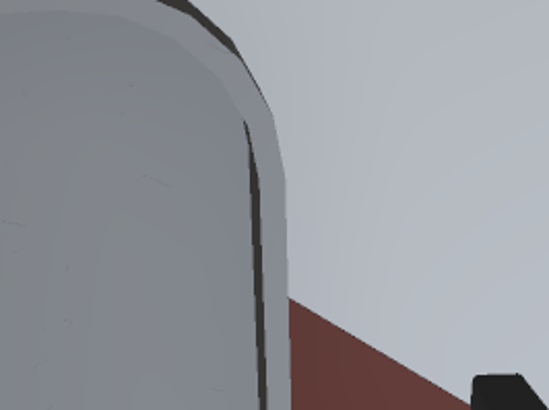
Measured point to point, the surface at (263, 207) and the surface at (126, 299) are 6.2cm apart.
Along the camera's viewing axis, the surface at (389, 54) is 20.9cm out.
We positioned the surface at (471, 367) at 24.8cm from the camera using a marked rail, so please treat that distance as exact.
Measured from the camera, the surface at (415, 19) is 20.7cm away.
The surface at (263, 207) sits 18.4cm from the camera.
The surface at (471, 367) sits 24.8cm from the camera.
